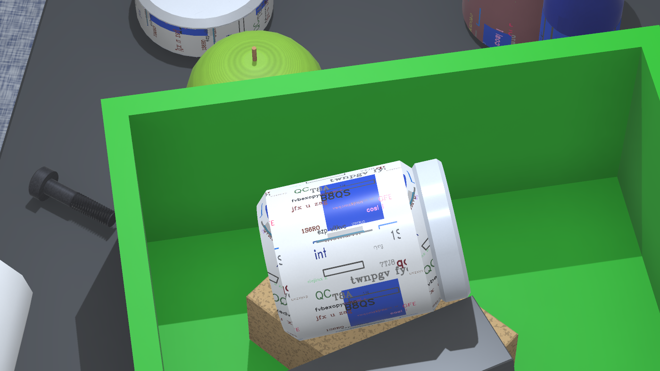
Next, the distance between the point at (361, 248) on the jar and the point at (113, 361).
Roughly 196 millimetres
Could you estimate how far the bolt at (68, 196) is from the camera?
Roughly 1124 millimetres
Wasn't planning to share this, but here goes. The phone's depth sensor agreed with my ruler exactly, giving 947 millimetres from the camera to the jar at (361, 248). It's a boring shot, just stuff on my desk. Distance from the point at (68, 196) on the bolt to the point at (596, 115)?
Roughly 302 millimetres
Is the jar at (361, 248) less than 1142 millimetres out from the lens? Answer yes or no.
Yes
